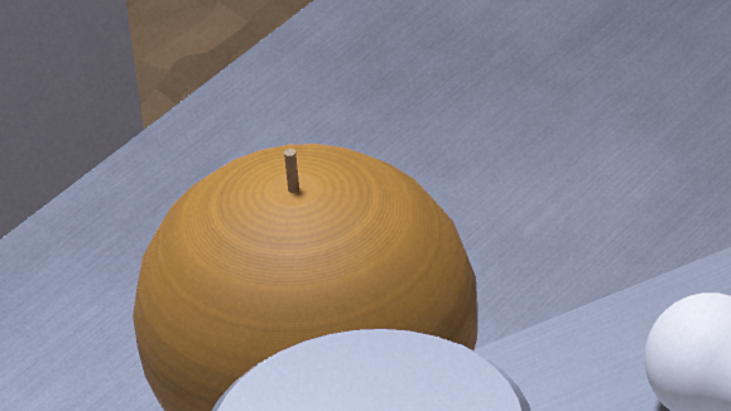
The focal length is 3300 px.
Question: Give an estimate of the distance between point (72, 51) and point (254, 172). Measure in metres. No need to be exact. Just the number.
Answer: 0.59

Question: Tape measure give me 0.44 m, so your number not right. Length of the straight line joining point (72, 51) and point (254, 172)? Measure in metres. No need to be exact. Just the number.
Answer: 0.44

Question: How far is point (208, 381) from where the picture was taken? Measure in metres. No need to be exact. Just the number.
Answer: 0.52

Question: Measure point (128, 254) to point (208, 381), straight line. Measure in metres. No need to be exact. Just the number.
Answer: 0.08

